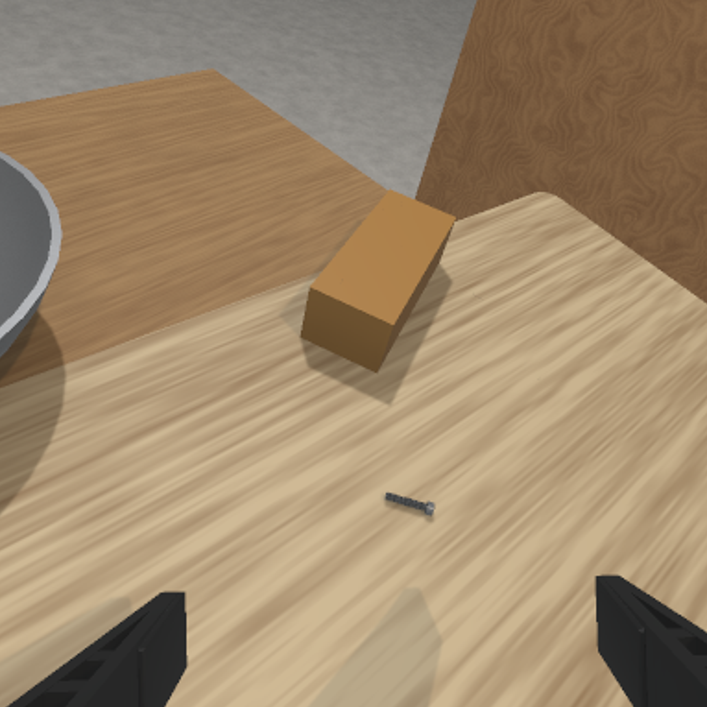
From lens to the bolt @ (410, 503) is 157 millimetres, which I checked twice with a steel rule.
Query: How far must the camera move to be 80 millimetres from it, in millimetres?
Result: 77
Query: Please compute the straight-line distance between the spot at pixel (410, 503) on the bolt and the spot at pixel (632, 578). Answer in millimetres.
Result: 62
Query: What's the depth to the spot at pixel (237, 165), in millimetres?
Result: 249
